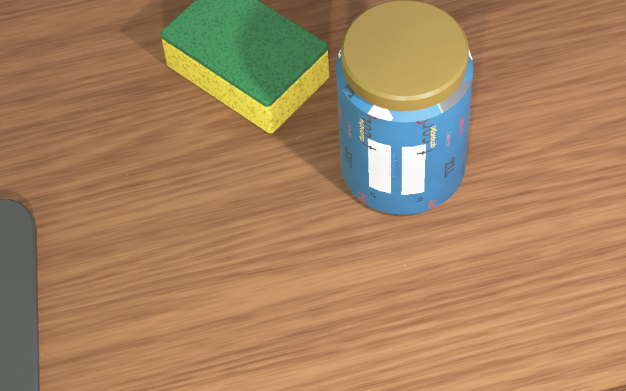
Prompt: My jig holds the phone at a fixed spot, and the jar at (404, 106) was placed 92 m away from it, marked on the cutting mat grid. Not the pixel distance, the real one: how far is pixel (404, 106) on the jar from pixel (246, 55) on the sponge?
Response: roughly 18.1 centimeters

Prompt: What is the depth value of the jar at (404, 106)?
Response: Roughly 92.1 centimeters. The 92 m figure must have the wrong number or unit.

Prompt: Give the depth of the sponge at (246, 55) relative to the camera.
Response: Maybe 106.2 centimeters.

